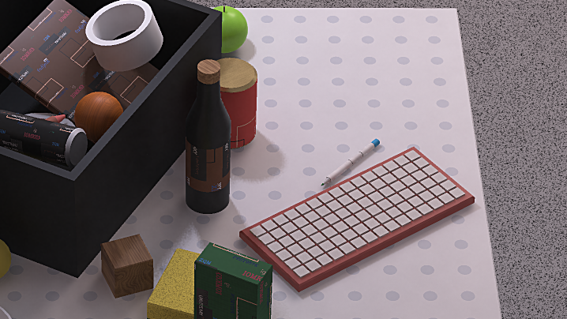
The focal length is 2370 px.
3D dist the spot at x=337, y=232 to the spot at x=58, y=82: 1.4 feet
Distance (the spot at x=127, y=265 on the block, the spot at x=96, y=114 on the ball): 0.8 feet
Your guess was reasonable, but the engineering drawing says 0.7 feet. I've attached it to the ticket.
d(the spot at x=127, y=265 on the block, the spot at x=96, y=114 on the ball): 0.7 feet
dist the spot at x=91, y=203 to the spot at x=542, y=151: 4.7 feet
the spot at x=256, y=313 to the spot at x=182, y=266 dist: 0.7 feet
